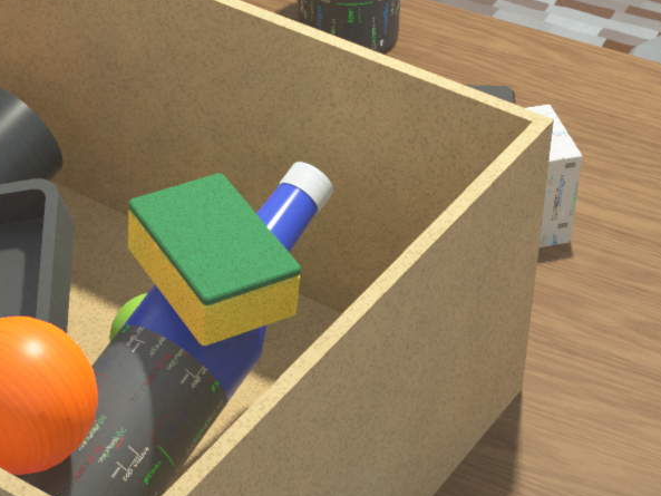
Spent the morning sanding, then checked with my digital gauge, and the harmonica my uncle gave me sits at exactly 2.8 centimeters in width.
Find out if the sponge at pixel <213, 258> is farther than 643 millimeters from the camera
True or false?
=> True.
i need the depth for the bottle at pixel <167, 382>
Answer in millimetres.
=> 997 millimeters.
